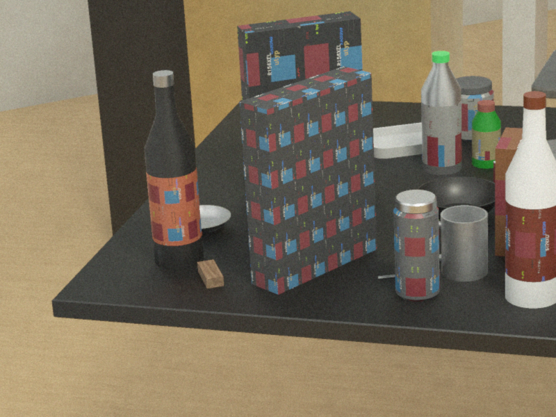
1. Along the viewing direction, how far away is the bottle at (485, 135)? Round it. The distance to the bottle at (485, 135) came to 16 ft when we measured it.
16 ft
